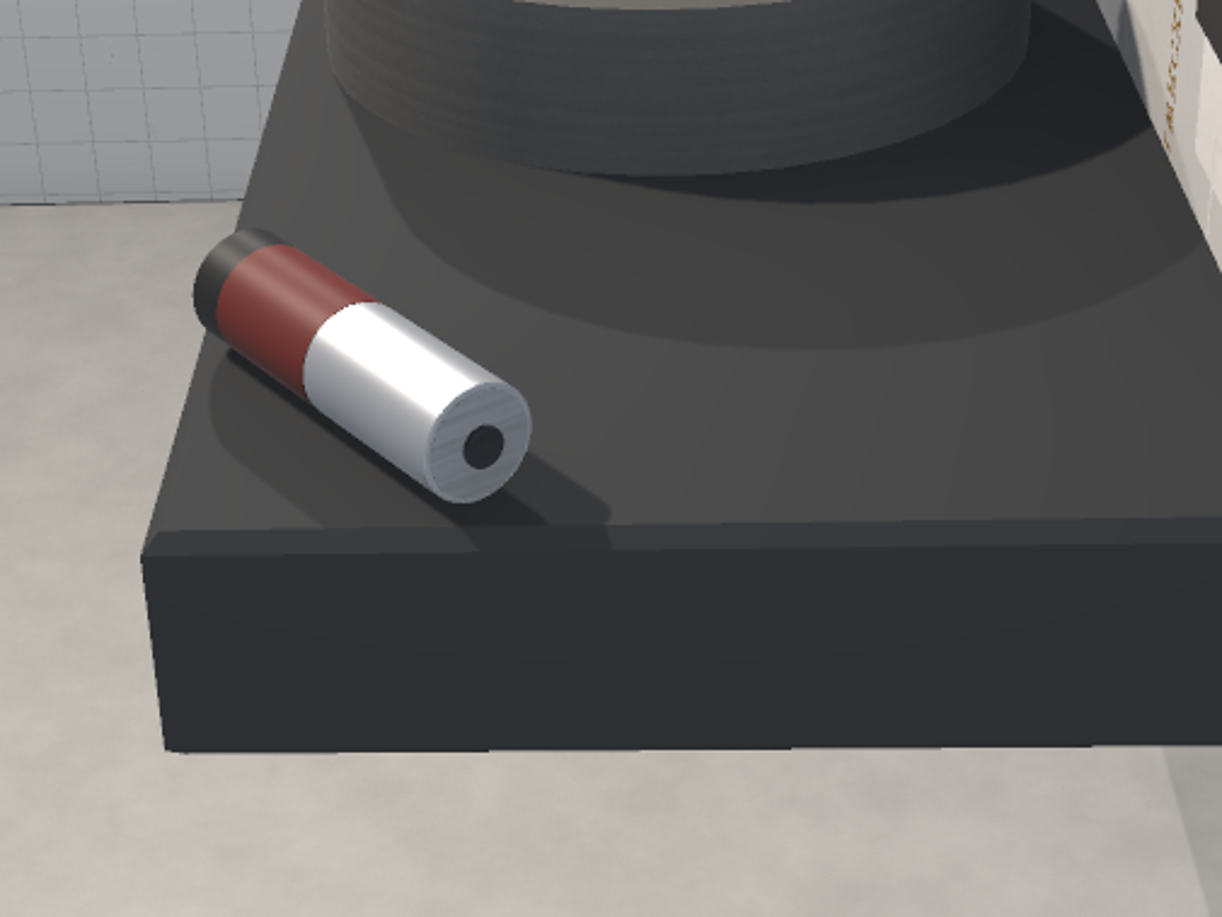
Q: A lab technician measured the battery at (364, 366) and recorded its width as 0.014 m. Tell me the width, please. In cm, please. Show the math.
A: Physical size = 1.4 cm (your figure)
So the width is 1.4 cm.
